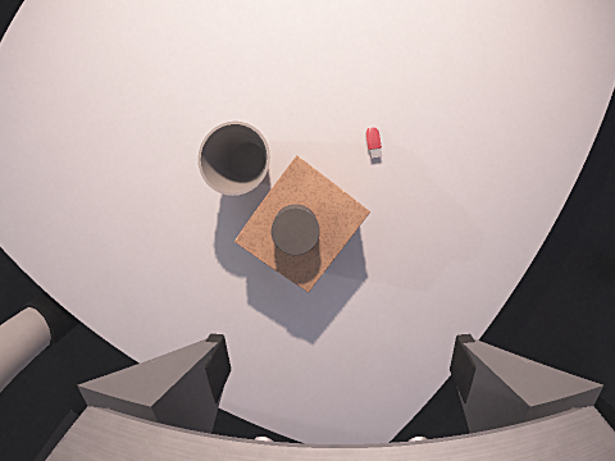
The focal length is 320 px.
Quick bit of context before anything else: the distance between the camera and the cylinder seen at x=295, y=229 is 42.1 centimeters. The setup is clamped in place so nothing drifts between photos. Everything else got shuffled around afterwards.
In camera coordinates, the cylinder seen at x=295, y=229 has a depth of 42.1 centimeters.
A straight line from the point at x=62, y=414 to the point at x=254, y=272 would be 261.3 centimeters long.
